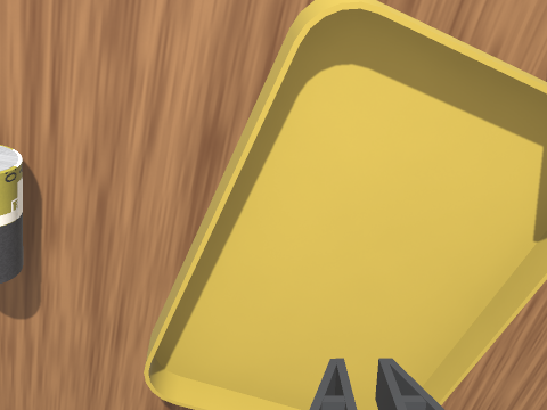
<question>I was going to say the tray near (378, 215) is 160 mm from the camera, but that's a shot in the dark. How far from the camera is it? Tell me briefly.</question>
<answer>That's 242 mm.</answer>
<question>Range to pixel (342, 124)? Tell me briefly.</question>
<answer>220 mm from the camera.</answer>
